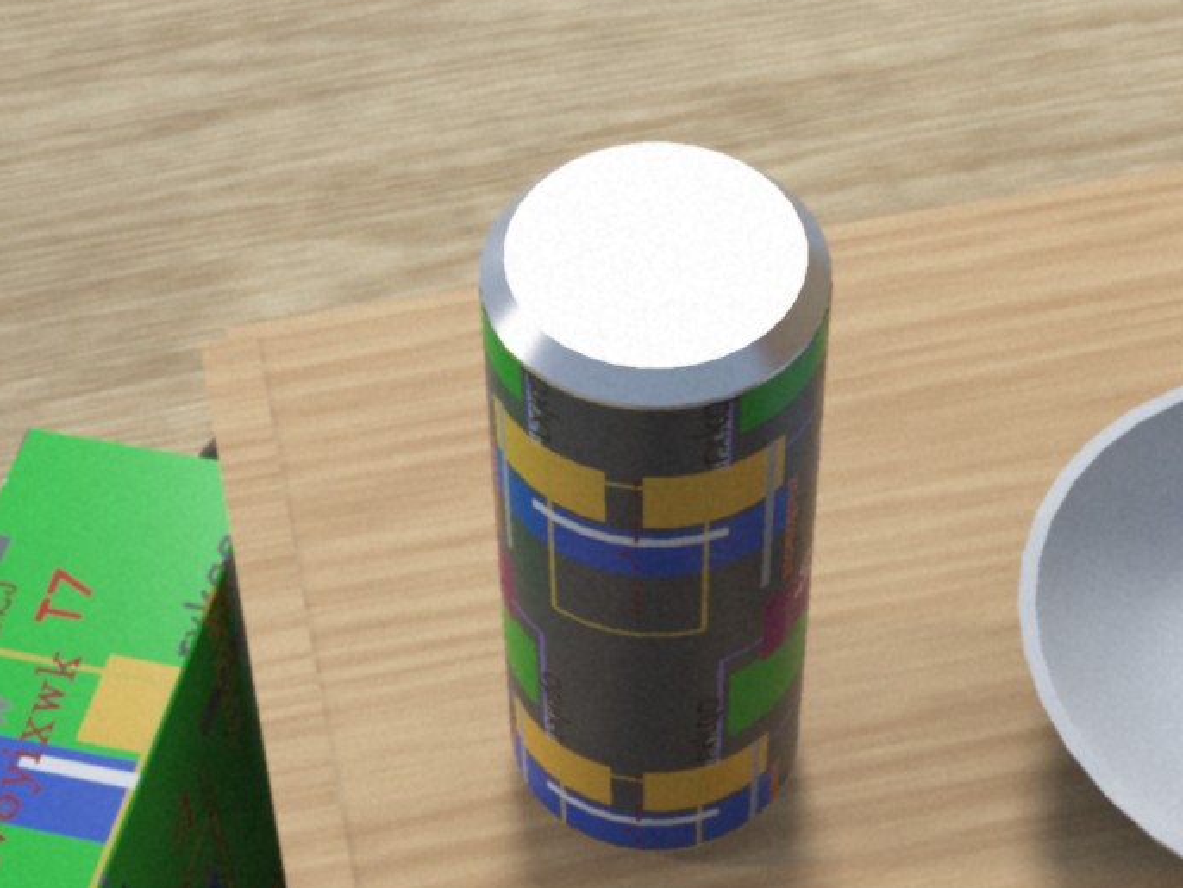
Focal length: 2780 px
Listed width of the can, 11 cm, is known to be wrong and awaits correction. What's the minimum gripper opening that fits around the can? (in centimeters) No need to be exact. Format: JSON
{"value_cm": 5}

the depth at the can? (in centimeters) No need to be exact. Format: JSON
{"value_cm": 41}

